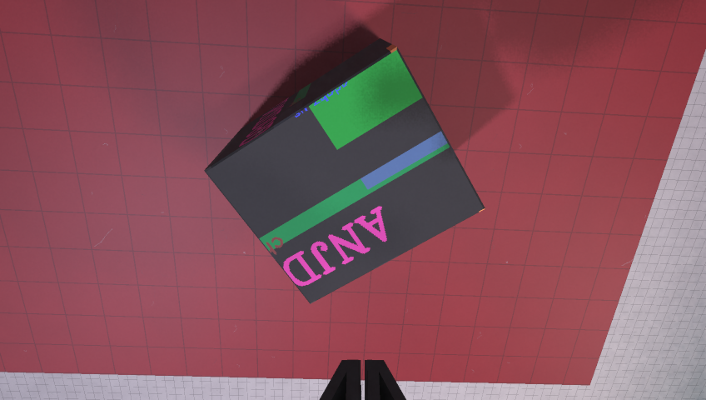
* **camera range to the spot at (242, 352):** 30.9 cm
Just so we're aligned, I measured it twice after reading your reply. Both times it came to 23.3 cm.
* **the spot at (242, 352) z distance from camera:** 23.3 cm
